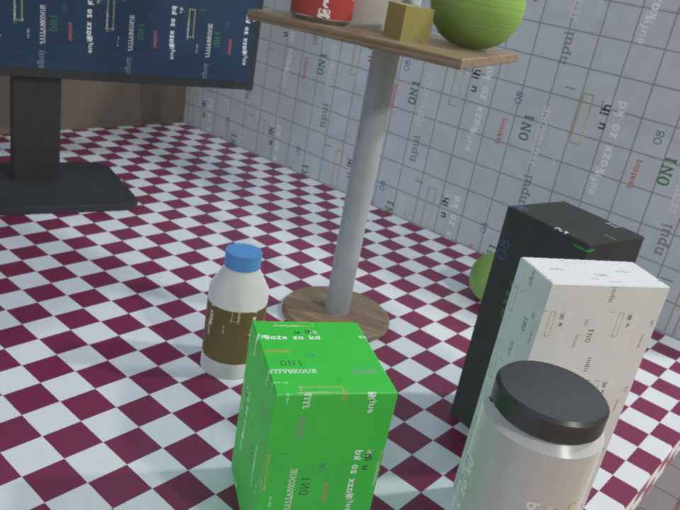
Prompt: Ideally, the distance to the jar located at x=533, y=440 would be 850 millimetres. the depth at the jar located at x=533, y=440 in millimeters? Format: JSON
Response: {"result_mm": 377}

